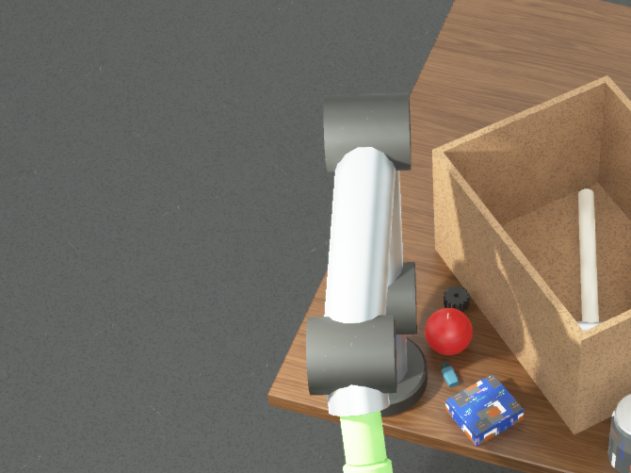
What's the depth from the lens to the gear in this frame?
265 centimeters
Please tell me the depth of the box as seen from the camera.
252 centimeters
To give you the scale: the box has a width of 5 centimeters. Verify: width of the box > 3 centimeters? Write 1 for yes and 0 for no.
1
